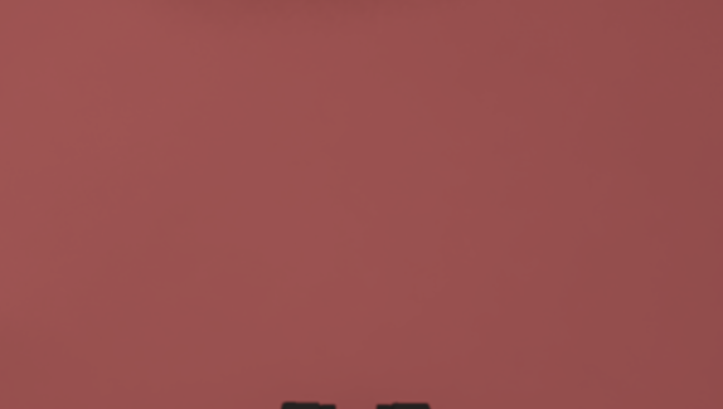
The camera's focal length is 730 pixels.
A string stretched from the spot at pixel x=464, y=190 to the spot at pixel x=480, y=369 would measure 3.4 centimeters.
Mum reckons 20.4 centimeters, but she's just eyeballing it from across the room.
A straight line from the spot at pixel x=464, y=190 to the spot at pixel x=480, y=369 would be 3.4 centimeters long.
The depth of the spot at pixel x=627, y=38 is 16 centimeters.
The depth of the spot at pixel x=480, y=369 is 12.3 centimeters.
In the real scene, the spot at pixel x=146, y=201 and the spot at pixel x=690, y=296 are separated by 9.9 centimeters, point to point.
